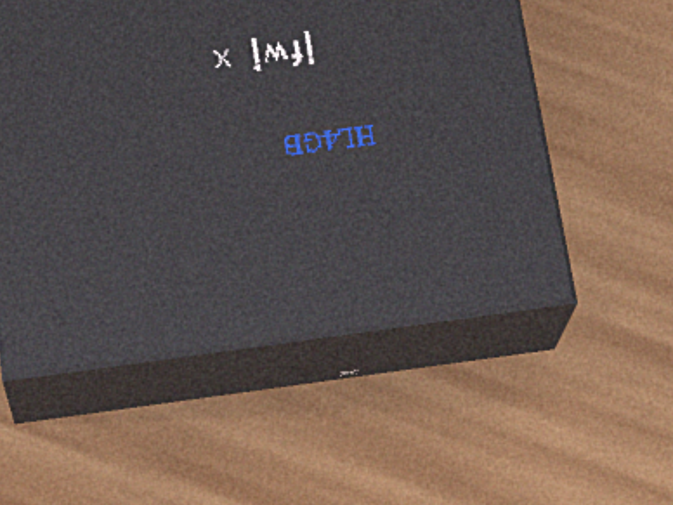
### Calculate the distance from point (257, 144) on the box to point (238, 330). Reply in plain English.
It's about 2.9 cm.

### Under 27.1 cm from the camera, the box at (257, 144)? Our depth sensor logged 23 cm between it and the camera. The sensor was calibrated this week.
yes

